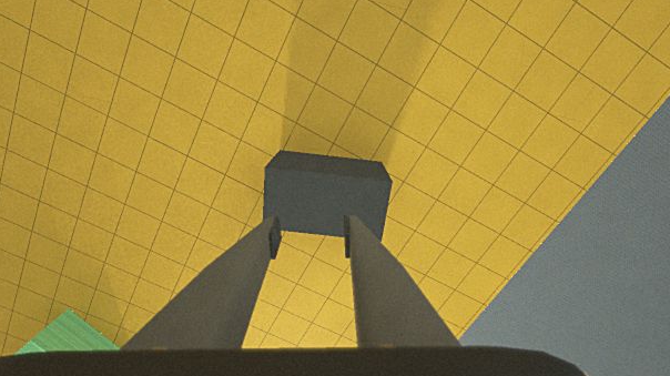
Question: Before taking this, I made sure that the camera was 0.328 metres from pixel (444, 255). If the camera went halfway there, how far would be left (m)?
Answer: 0.164 m.

